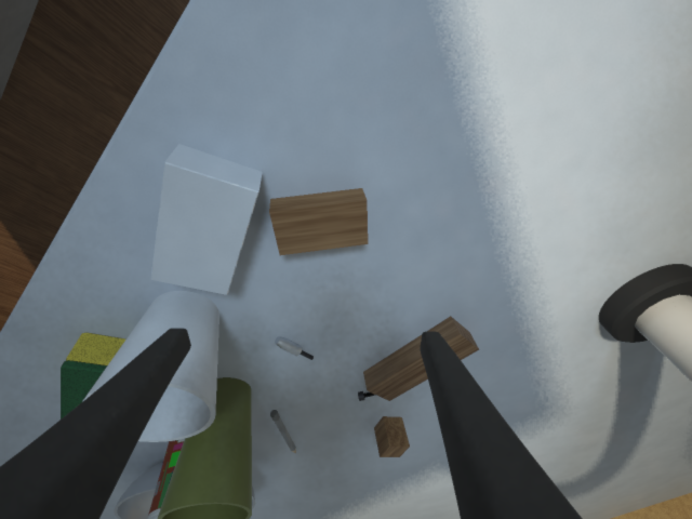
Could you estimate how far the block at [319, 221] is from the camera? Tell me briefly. Relative to the camera, the block at [319, 221] sits at a depth of 0.197 m.
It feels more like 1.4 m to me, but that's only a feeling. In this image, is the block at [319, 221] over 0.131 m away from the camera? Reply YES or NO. YES
